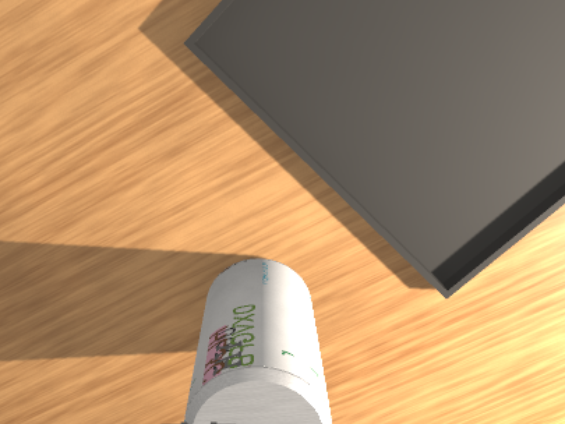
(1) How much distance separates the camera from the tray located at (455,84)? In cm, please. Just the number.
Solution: 32.6
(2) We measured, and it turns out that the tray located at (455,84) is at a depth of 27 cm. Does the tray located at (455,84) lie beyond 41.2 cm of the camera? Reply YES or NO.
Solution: NO
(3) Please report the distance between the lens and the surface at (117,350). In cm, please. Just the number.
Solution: 31.4
